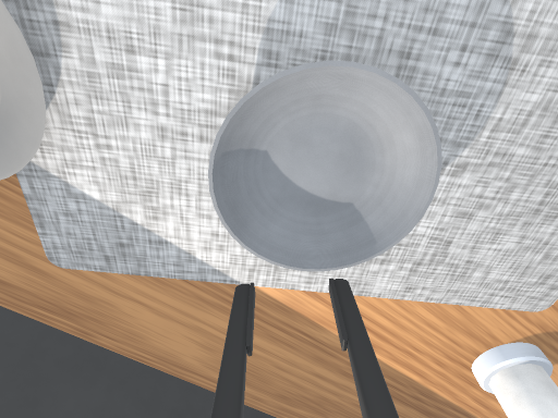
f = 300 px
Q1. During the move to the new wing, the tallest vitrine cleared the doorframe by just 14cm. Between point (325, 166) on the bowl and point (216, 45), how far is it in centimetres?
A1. 12

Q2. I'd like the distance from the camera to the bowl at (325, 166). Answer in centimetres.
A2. 24.6

